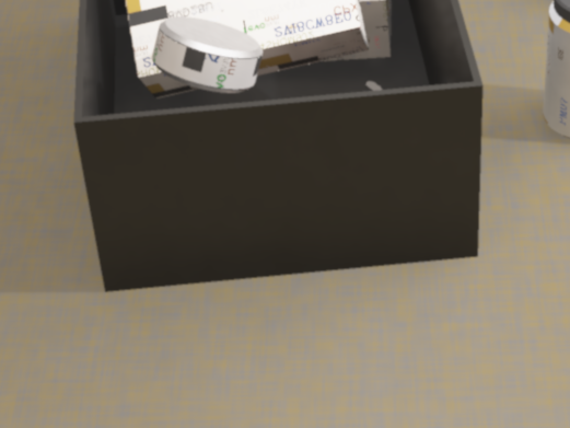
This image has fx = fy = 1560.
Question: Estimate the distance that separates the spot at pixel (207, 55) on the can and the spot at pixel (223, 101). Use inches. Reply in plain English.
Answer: The straight-line distance between the spot at pixel (207, 55) on the can and the spot at pixel (223, 101) is 8.7 inches.

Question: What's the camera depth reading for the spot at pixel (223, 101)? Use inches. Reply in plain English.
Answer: The camera sees the spot at pixel (223, 101) at a depth of 56.2 inches.

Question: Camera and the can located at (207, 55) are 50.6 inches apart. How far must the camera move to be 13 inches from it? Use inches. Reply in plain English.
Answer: It works out to 37.6 inches.

